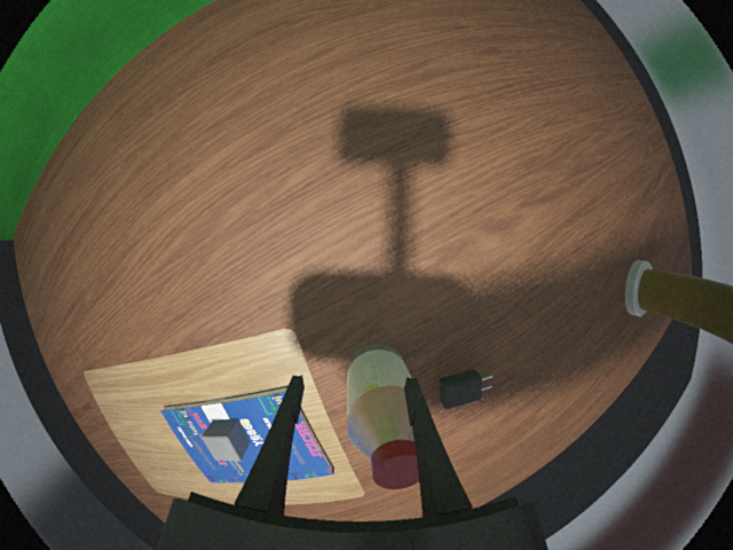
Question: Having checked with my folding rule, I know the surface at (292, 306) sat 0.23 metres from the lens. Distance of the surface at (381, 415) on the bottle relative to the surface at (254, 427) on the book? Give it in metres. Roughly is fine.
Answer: 0.18 metres.

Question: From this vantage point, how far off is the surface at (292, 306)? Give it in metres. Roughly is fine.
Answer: 0.23 metres.

